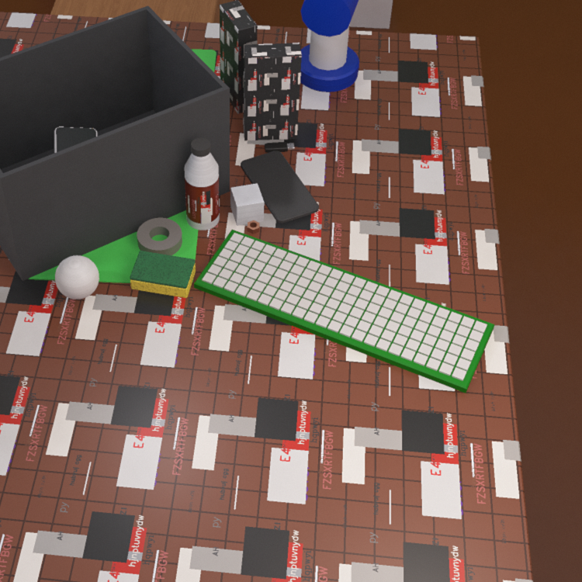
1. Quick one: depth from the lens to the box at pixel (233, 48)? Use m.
1.85
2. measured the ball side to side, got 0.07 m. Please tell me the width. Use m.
0.07
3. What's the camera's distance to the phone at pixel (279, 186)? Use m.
1.93
